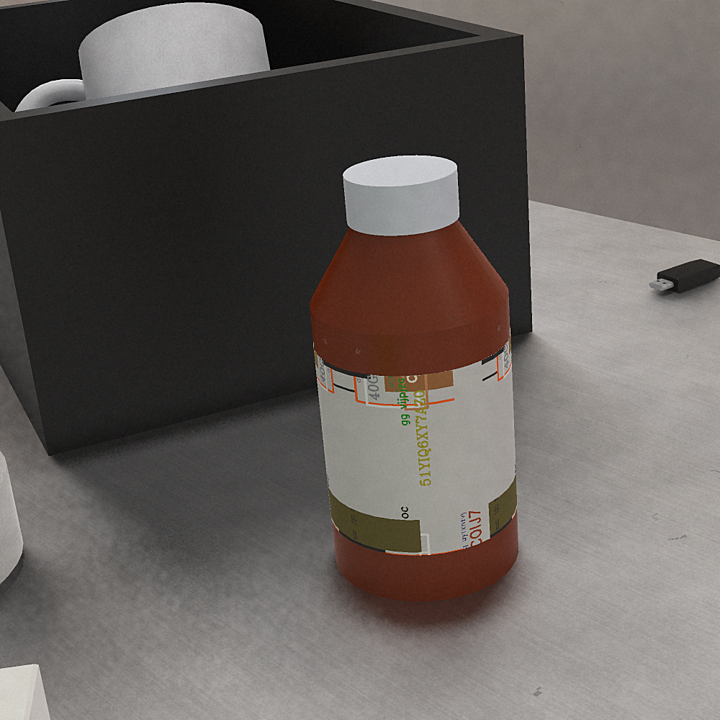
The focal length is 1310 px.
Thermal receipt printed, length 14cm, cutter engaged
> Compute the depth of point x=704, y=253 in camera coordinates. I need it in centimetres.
60.5cm
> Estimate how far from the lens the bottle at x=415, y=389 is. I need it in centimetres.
33.7cm
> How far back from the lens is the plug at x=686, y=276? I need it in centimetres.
56.2cm
